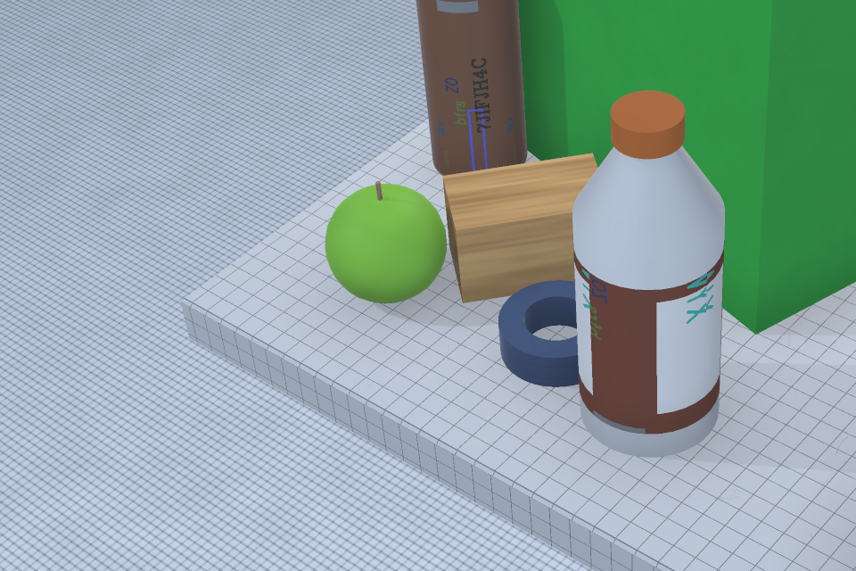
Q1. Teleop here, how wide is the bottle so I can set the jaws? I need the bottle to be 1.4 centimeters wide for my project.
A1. approximately 6.3 centimeters

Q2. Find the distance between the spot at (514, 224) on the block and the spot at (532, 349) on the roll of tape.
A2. approximately 6.8 centimeters

